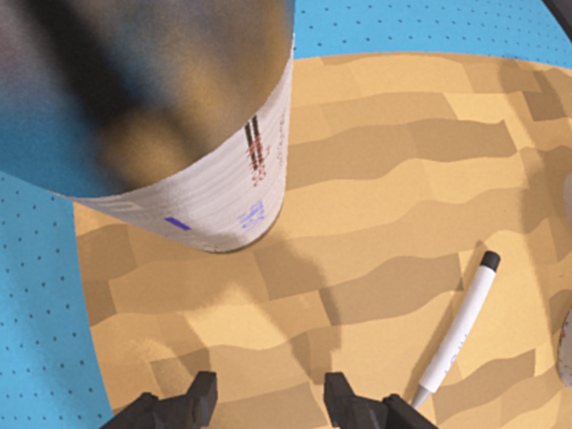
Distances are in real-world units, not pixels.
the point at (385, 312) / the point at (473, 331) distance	6 centimeters
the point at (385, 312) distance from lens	15 centimeters
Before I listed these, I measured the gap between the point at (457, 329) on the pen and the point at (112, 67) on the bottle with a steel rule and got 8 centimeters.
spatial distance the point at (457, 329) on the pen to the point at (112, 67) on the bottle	8 centimeters
